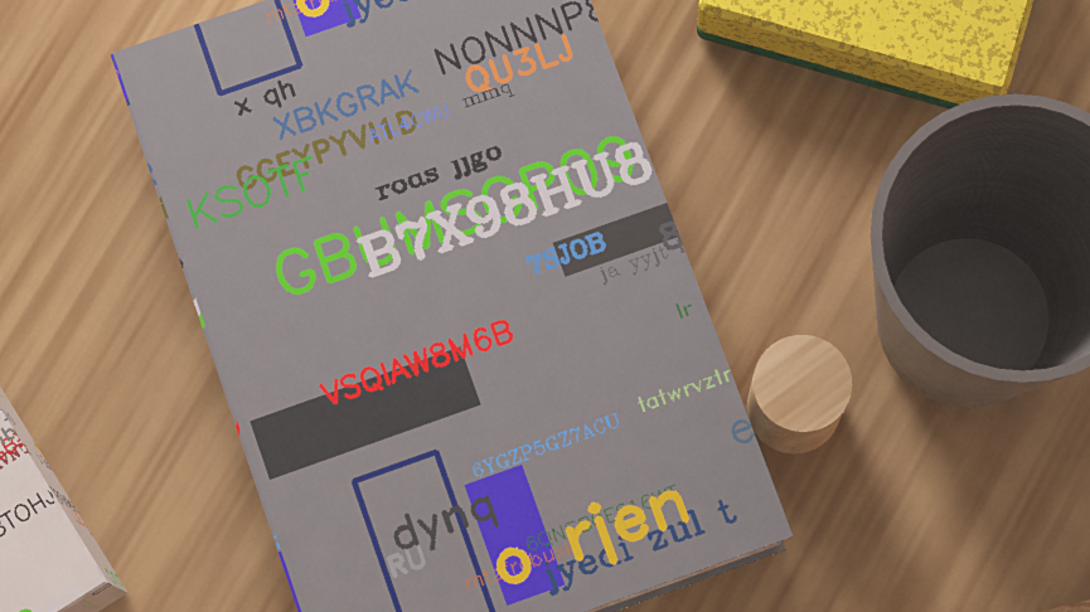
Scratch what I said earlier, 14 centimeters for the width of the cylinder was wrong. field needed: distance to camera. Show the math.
Actual size ~ 2.7 cm
Endpoints: (755, 372), (841, 415)
Apparent size = sqrt((841 - 755)**2 + (415 - 372)**2) = 96 px
Focal length ~ 2420 px
Distance from the camera = focal length * actual size / apparent size = 2420 * 2.7 / 96 = 68.1 cm
